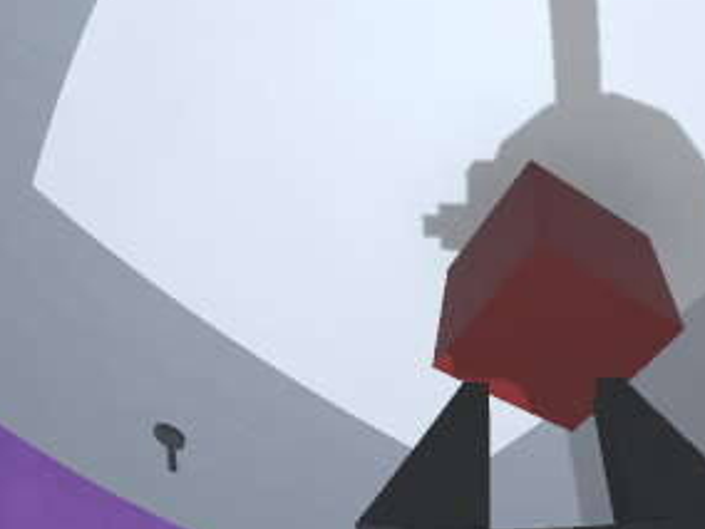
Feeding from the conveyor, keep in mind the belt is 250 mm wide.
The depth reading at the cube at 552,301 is 159 mm.
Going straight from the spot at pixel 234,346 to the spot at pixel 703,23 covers 247 mm.
